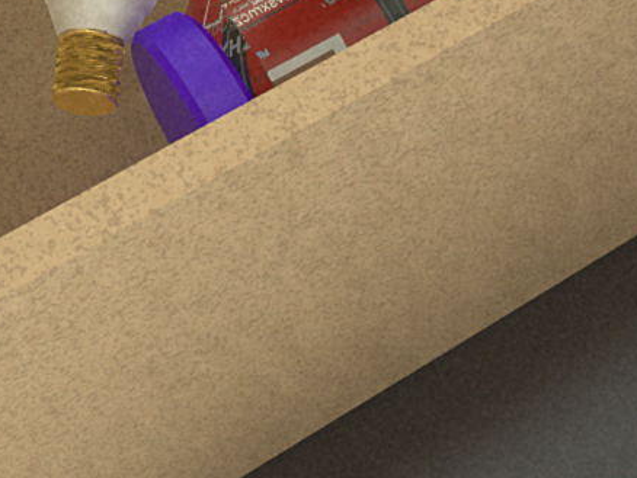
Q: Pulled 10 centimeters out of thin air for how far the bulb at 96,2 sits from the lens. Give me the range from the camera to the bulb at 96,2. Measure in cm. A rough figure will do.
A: about 36 centimeters
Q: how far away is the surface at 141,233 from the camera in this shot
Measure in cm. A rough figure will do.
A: about 23 centimeters
